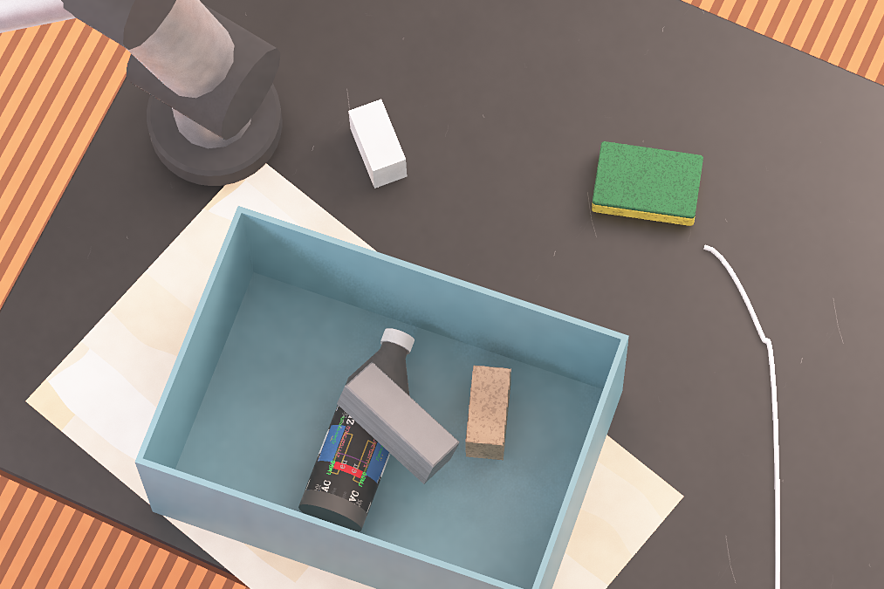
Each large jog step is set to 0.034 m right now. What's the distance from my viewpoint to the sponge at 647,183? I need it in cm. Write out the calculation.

Actual span ≈ 10.0 cm
Opposite edges: (596, 176), (698, 191)
Span in the image = √((698 − 596)² + (191 − 176)²) = 103 px
Focal length ≈ 3400 px
Depth = focal length × actual span / span in the image = 3400 × 10.0 / 103 = 330.1 cm
